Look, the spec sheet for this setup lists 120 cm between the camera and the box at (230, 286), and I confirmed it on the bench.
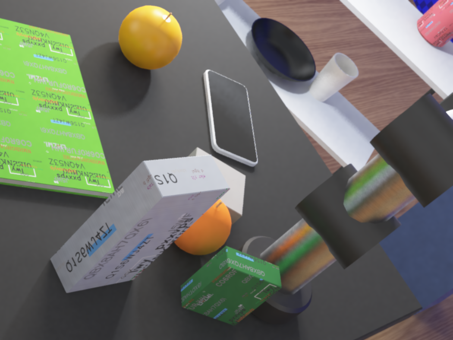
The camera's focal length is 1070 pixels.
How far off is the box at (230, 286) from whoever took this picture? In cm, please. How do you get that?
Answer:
Distance = 120.0 cm (given)
There's nothing to calculate: the depth is 120.0 cm.
